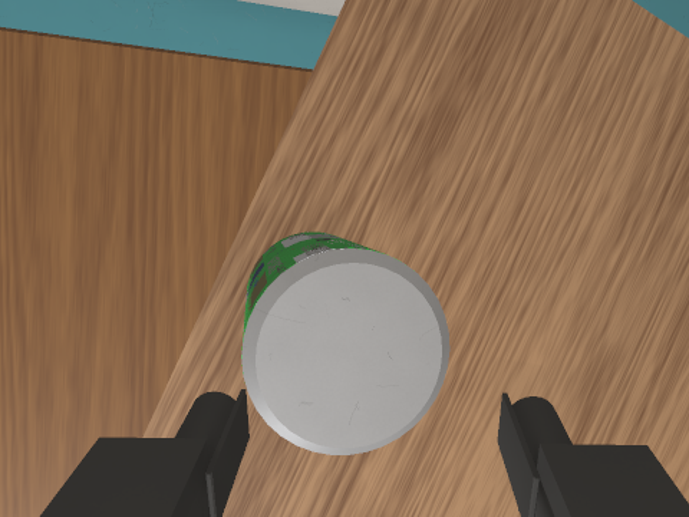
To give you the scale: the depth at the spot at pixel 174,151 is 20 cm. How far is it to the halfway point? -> 10 cm
